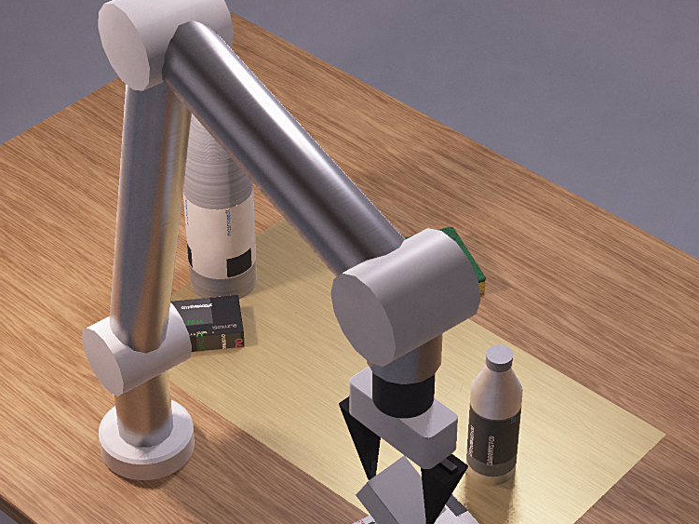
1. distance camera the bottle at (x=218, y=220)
7 ft
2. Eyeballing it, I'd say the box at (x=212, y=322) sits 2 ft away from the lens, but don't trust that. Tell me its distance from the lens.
7 ft
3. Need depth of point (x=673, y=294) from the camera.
8 ft
